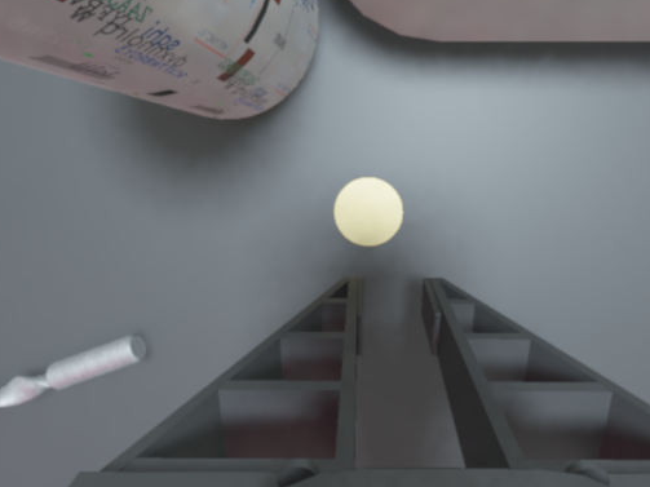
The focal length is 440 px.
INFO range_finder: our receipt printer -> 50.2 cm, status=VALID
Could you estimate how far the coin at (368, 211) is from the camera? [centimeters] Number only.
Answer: 15.6
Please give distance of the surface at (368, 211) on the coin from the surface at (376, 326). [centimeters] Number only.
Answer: 4.4
